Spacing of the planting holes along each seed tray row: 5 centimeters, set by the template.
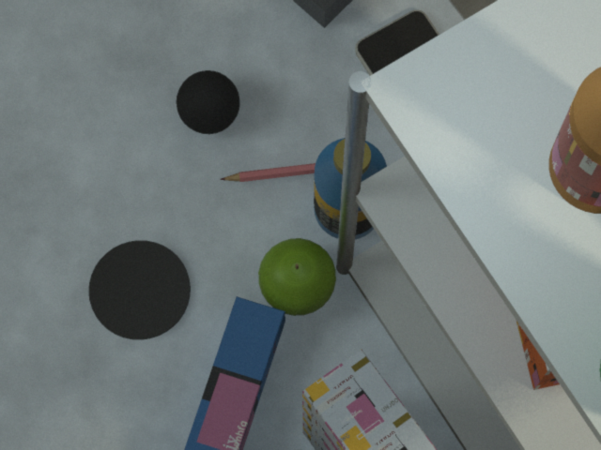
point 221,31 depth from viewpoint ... 154 centimeters
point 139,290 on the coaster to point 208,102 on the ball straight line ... 18 centimeters
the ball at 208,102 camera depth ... 146 centimeters
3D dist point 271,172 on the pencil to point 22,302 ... 25 centimeters
